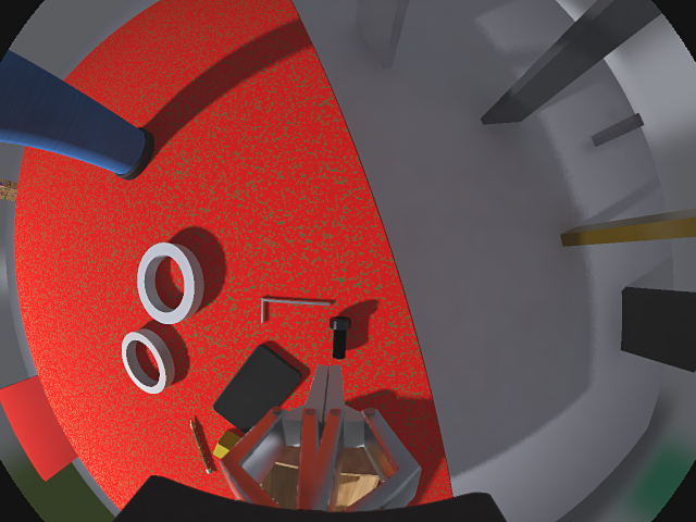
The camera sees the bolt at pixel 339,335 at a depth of 27.3 centimeters.
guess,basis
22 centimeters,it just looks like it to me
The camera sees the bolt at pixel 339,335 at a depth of 27.3 centimeters.
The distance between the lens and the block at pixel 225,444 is 25.5 centimeters.
